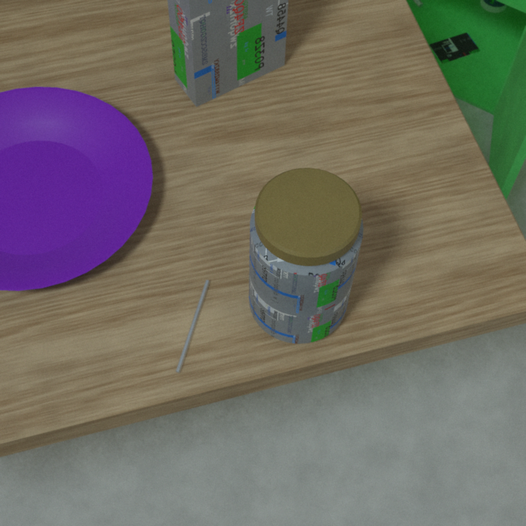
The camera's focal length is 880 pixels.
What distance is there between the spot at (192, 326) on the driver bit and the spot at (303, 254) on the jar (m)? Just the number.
0.151
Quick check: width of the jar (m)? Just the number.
0.075
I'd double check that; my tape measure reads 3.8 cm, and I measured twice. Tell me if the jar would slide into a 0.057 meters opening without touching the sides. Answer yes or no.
Yes
